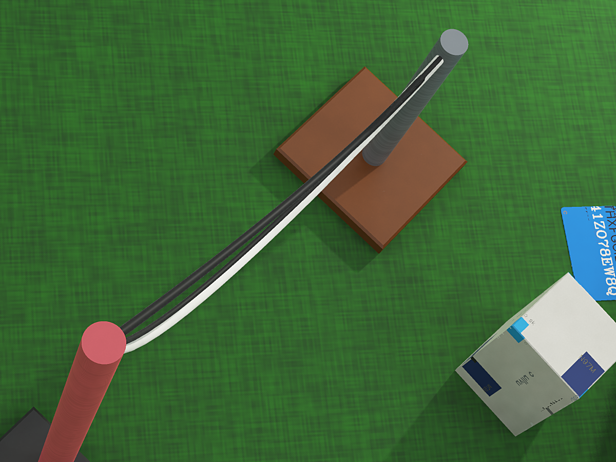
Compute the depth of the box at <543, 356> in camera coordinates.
about 40.6 inches
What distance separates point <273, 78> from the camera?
about 47.3 inches
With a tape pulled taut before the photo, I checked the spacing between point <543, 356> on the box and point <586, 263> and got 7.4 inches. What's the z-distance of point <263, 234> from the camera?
about 34.6 inches
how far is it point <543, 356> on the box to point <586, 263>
7.4 inches
